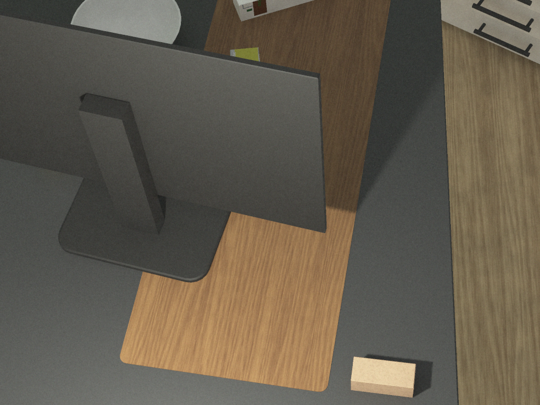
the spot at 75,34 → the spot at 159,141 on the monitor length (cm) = 19.1
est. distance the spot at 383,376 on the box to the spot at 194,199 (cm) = 33.5
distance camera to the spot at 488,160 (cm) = 236.1
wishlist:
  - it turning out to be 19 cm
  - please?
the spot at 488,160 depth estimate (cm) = 236.1
